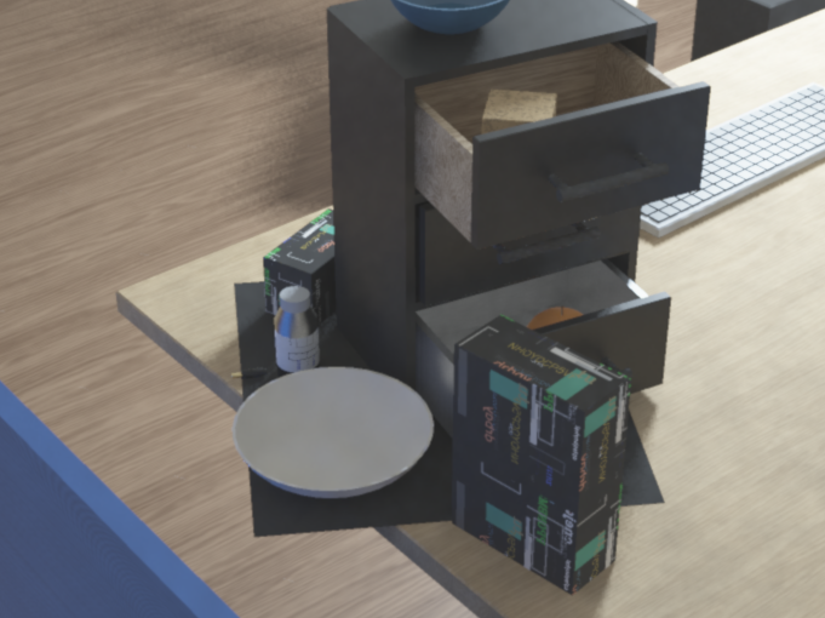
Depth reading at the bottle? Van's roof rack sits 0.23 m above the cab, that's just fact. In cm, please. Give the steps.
Physical size ≈ 8.9 cm
Edge pixels: (294, 286), (298, 371)
Size in pixels = sqrt((298 - 294)^2 + (371 - 286)^2) = 85 px
Focal length ≈ 1710 px
Distance = focal length * physical size / size in pixels = 1710 * 8.9 / 85 = 179.0 cm
